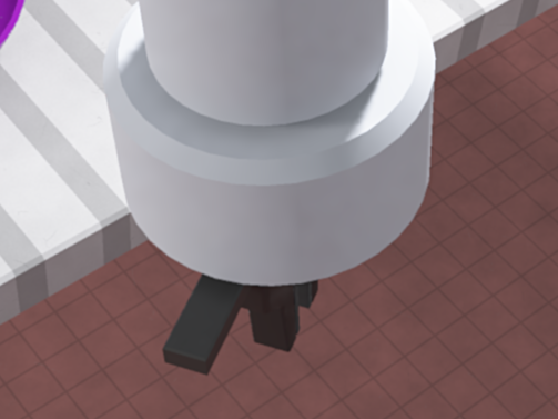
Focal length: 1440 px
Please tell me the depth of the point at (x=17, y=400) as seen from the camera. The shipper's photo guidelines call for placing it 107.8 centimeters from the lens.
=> 147.1 centimeters.
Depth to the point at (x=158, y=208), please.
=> 29.9 centimeters.
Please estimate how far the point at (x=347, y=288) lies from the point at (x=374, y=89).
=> 129.5 centimeters.
